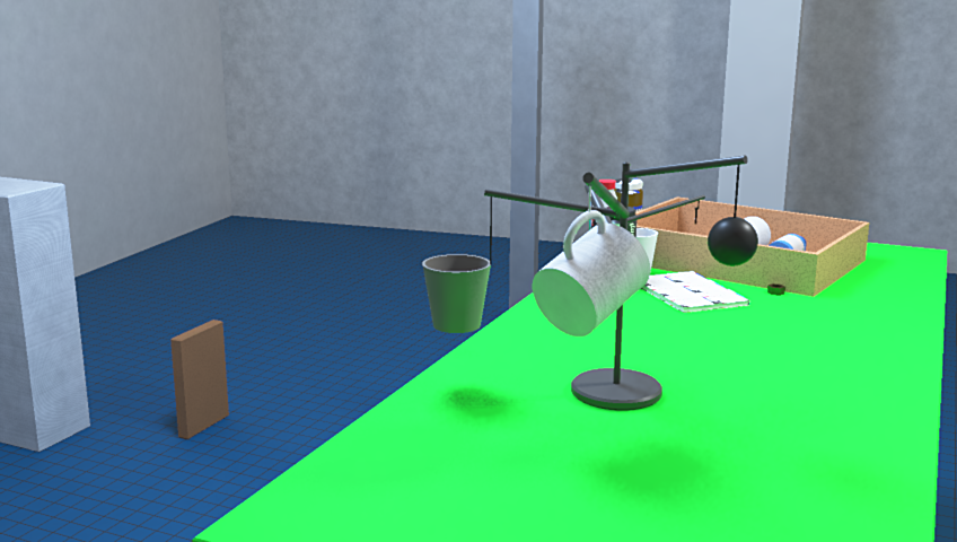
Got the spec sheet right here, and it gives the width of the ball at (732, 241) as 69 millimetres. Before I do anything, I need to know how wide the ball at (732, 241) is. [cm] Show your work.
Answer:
Real size = 6.9 cm (your figure)
There's nothing to calculate: the width is 6.9 cm.
